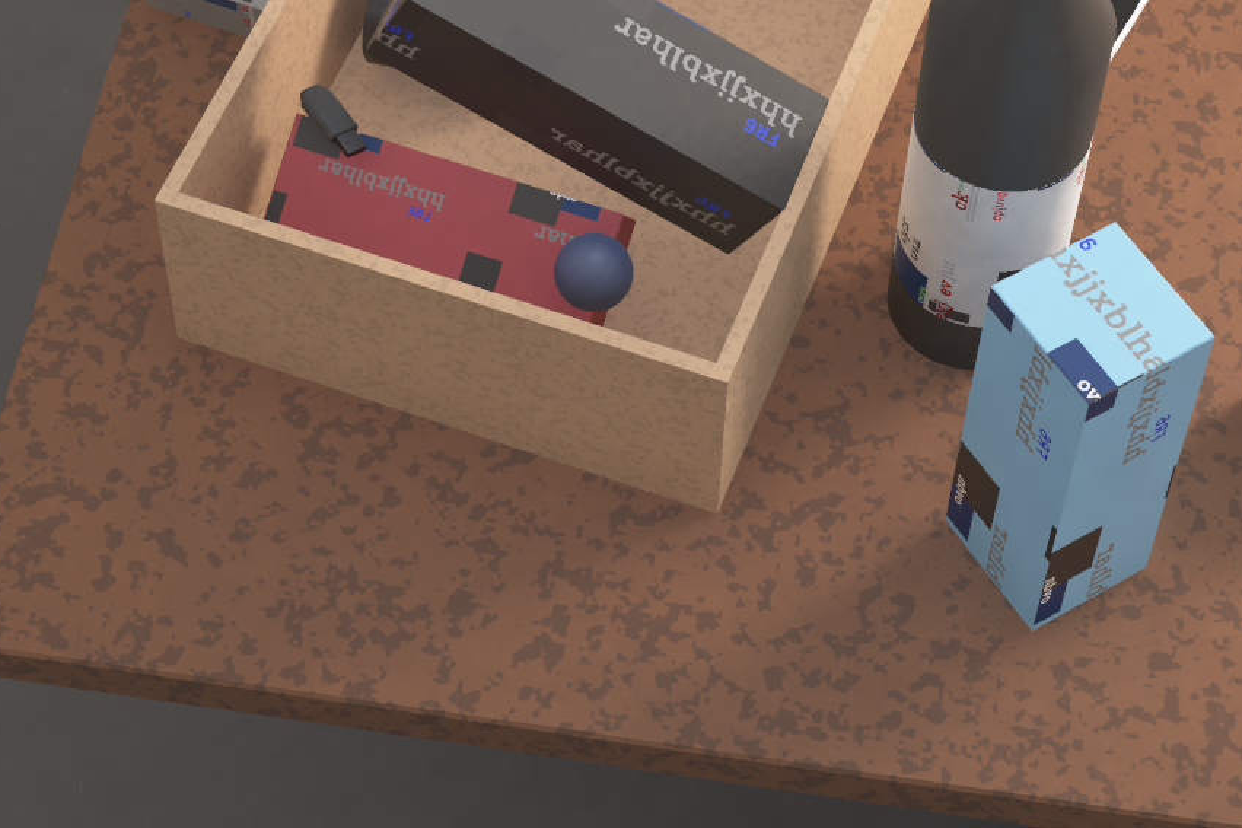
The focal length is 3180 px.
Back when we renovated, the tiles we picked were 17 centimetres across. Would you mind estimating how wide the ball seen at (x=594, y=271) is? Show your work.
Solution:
Distance from the camera ~ 158.3 cm
Endpoints: (554, 271), (633, 271)
Span in pixels = 633 - 554 = 79 px
Actual span = distance from the camera * span in pixels / focal length = 158.3 * 79 / 3180 = 3.9 cm
